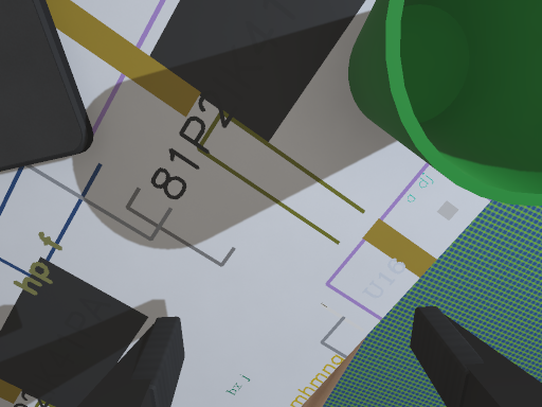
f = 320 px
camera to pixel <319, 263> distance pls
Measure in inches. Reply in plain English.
It's 6.8 inches away.
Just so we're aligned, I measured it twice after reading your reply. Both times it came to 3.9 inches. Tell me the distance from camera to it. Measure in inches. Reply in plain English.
3.9 inches from the camera.
